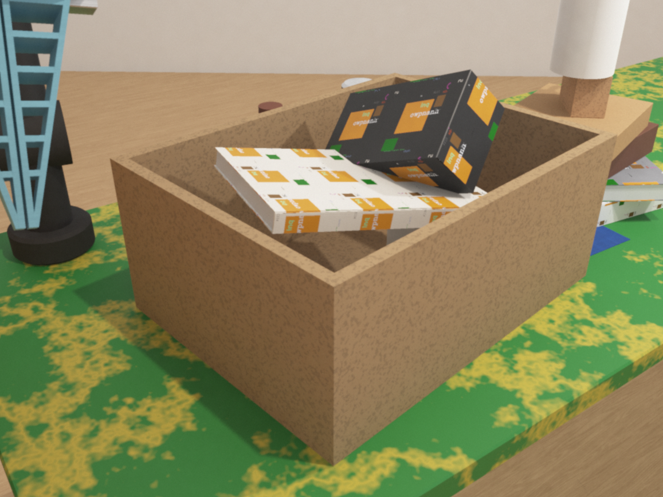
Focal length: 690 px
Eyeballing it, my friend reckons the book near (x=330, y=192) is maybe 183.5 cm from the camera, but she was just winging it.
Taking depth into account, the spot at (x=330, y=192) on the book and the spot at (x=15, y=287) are 39.3 cm apart.
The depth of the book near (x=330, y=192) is 60.3 cm.
